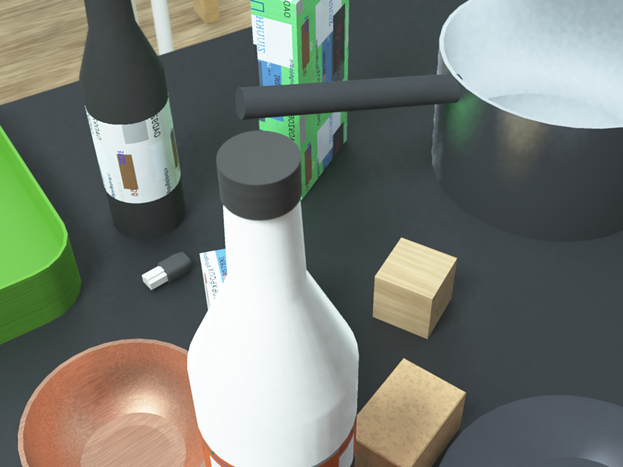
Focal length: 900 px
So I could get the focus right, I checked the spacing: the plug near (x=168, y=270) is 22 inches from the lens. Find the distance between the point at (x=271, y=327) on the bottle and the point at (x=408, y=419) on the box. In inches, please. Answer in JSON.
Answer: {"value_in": 7.1}
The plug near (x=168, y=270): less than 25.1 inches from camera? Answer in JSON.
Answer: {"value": true}
